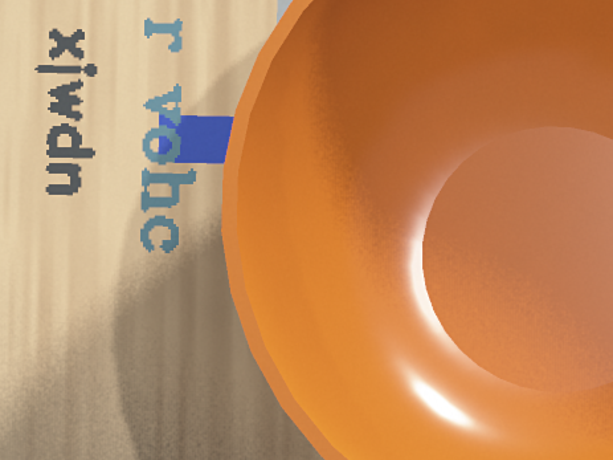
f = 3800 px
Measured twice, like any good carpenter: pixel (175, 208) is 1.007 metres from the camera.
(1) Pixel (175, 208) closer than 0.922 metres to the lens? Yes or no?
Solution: no
